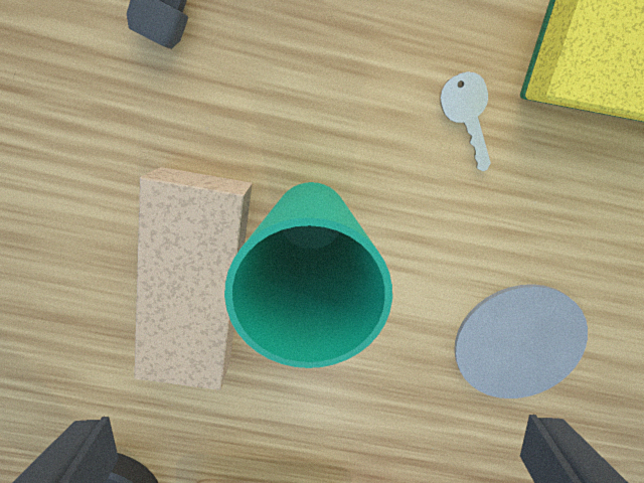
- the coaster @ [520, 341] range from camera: 29.1cm
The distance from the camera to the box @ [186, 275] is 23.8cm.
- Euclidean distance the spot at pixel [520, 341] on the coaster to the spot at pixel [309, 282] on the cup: 16.8cm
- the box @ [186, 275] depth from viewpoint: 23.8cm
